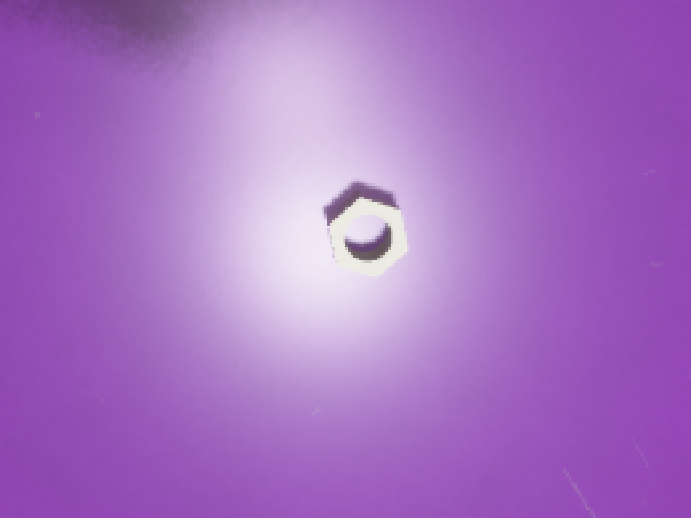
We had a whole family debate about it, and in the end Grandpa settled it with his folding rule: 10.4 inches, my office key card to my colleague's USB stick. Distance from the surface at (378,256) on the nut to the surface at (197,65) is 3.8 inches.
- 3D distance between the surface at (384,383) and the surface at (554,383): 2.7 inches
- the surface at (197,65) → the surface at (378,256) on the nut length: 3.8 inches
